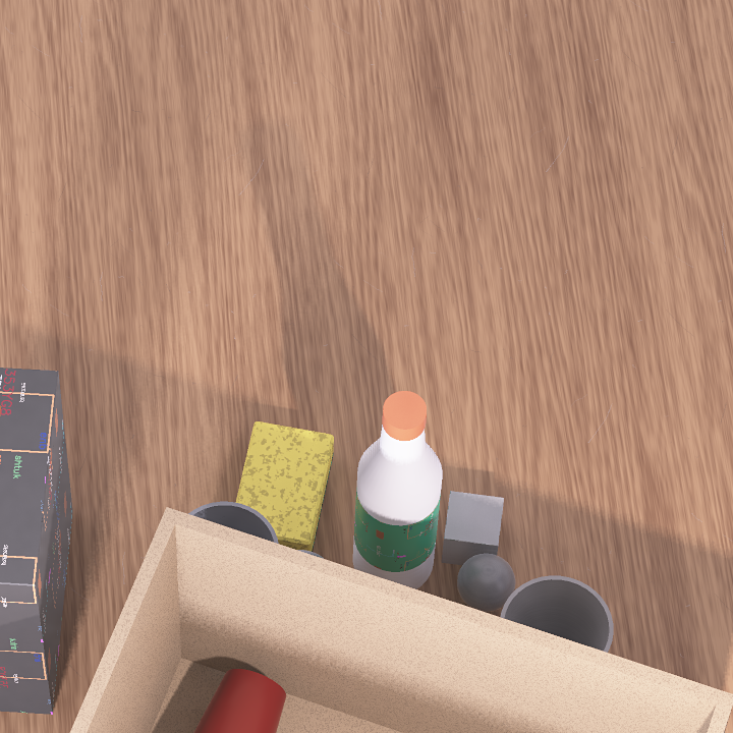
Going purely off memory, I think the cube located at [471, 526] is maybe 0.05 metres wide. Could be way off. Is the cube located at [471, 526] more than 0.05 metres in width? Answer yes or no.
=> no
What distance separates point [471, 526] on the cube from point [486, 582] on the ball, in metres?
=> about 0.05 metres
